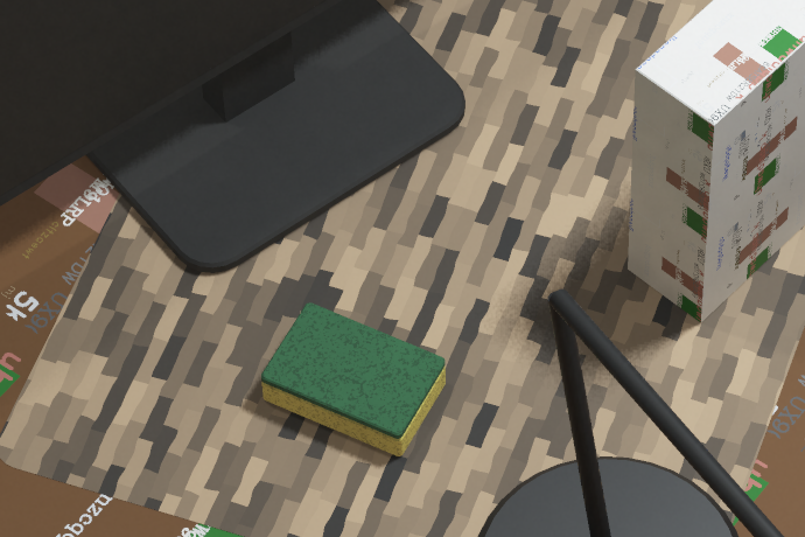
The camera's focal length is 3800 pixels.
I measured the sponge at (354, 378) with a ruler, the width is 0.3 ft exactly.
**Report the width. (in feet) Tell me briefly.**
0.3 ft wide.

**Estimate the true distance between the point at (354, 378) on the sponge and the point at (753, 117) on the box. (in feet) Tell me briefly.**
I get 1.3 ft.

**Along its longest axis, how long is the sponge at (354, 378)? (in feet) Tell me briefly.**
0.5 ft.

